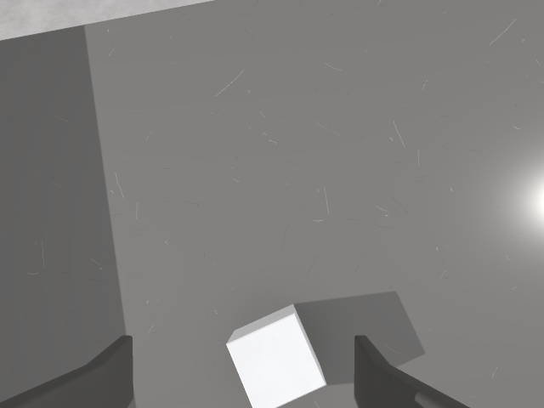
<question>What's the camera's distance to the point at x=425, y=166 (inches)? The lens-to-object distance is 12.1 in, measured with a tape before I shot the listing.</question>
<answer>12.1 in</answer>
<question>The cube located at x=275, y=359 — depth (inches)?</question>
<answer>9.8 in</answer>
